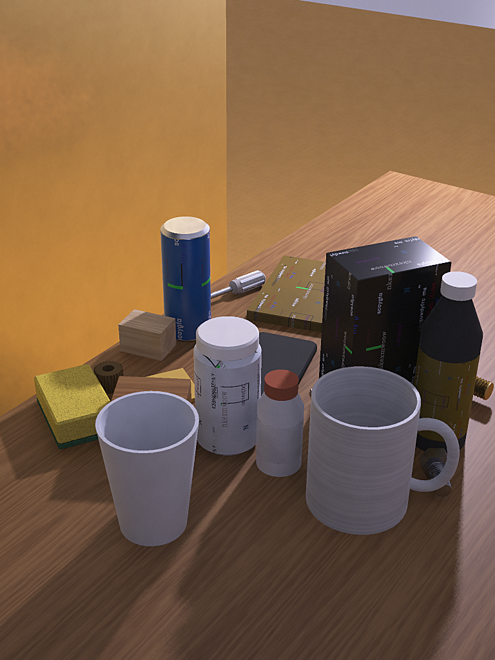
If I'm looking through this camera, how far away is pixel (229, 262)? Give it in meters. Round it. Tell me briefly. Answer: It's about 2.6 m away.
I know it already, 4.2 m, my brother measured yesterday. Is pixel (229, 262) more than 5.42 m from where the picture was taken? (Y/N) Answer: N
